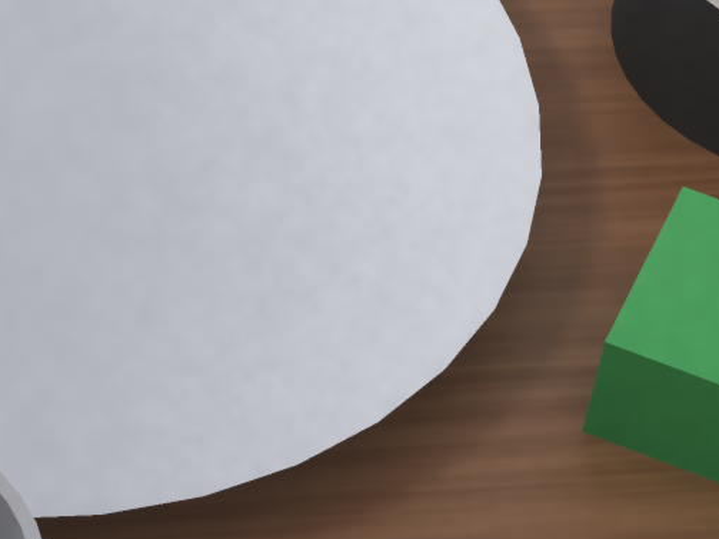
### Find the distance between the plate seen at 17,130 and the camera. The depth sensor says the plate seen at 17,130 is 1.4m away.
1.4m

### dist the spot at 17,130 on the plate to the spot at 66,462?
0.131m

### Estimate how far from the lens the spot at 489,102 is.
1.407m

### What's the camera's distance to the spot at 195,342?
1.353m

